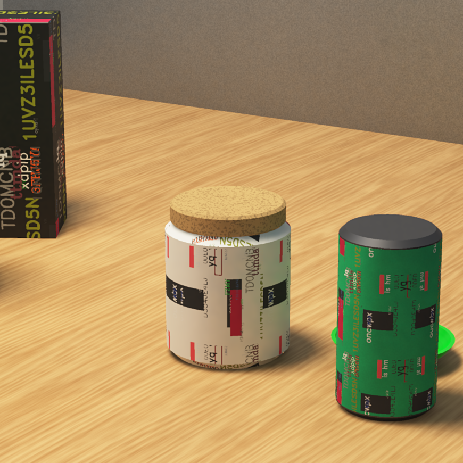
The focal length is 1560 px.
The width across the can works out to 6 cm.
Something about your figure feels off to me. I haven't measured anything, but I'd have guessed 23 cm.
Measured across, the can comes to 6 cm.
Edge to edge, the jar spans 9 cm.
